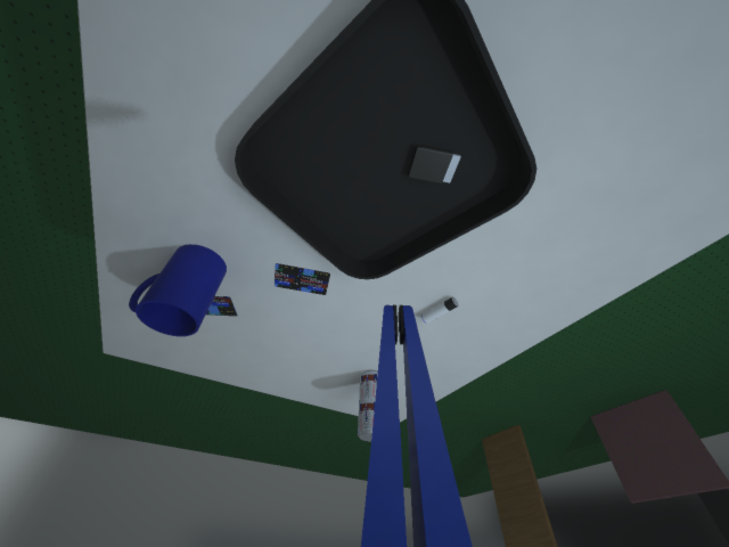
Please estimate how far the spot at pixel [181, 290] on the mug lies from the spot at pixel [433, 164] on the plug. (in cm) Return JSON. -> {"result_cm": 34.7}
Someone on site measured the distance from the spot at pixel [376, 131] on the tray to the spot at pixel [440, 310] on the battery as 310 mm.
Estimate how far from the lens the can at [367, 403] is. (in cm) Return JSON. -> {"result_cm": 65.5}
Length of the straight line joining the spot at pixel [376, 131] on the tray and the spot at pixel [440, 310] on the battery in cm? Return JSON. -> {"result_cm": 31}
